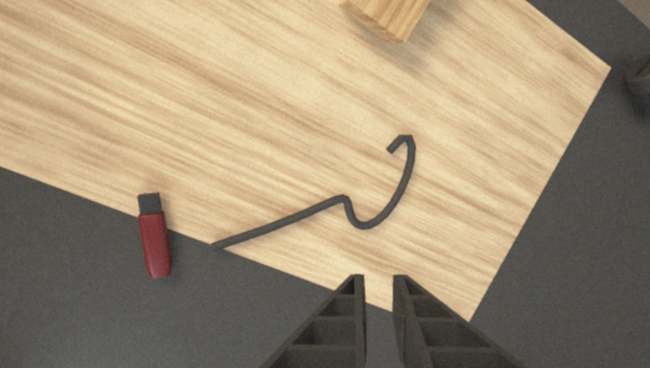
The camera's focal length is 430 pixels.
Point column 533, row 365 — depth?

Approx. 38 cm

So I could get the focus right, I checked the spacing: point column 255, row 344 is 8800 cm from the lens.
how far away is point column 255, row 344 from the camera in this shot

8800 cm can't be right. It looks like about 30.7 cm.

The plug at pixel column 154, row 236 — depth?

Approx. 26.2 cm

